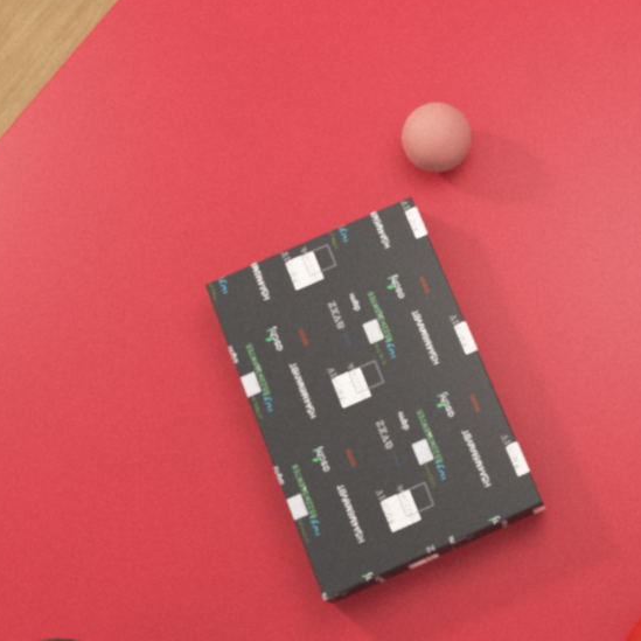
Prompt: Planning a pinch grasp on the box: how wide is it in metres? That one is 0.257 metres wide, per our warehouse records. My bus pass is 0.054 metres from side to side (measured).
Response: 0.257 metres

